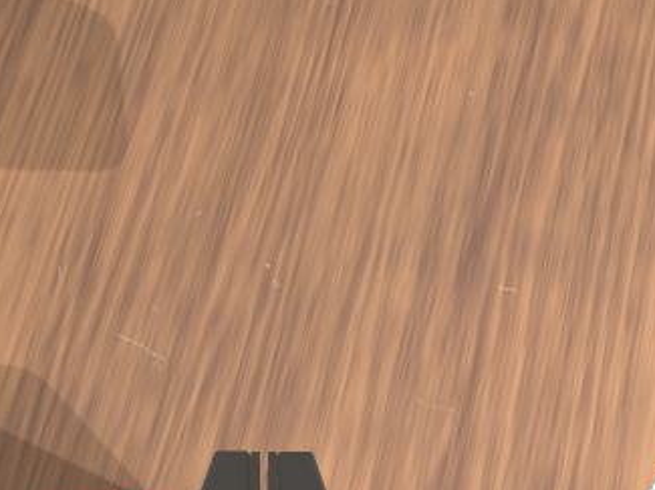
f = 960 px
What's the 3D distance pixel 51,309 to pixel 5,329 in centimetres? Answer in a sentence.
My estimate is 2cm.
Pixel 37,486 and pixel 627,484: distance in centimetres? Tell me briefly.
About 22.6cm.
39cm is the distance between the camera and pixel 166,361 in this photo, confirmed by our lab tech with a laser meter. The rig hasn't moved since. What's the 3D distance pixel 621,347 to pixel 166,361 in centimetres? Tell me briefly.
Straight line: 18cm.
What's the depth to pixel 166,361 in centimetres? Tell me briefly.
From what you told me, 39cm.
